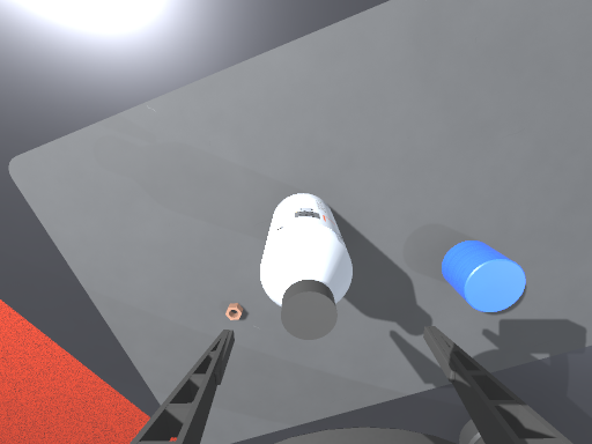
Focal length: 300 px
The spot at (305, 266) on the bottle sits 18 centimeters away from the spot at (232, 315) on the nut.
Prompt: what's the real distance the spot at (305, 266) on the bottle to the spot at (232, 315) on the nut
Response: 18 centimeters

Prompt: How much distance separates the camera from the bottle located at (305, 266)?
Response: ~16.3 centimeters

